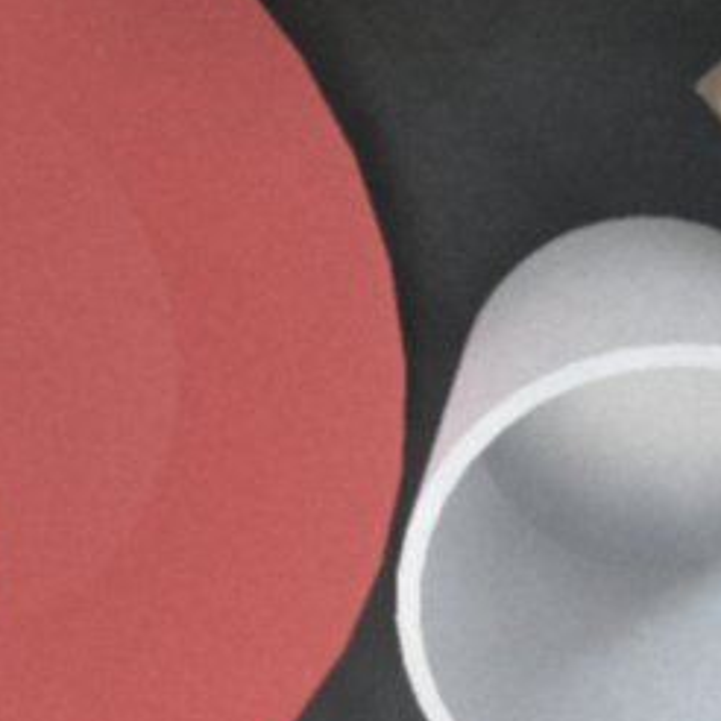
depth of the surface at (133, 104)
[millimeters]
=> ~233 millimetres
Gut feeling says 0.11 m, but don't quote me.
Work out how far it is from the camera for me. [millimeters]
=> ~233 millimetres
